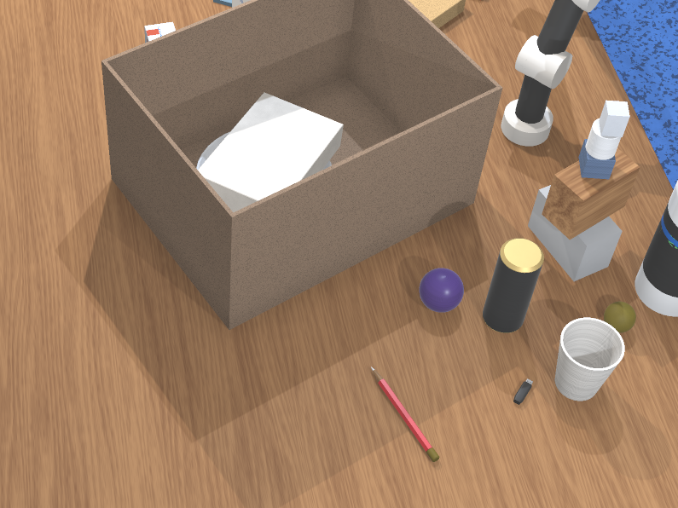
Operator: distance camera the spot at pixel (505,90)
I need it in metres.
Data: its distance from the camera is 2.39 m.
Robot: 2.39 m
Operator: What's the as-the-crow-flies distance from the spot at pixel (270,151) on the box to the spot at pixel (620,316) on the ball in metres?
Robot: 0.62 m
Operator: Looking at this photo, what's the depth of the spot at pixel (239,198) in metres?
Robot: 2.03 m
